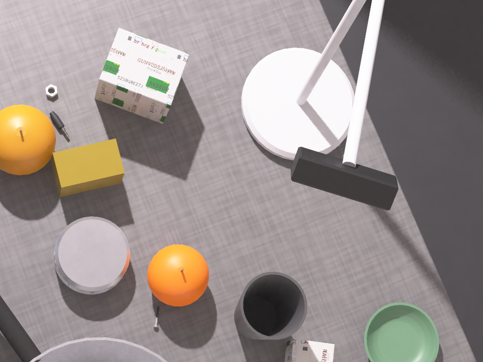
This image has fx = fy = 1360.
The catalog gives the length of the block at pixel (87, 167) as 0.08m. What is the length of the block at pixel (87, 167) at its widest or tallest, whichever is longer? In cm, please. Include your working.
Physical size = 8.0 cm (your figure)
There's nothing to calculate: the length is 8.0 cm.
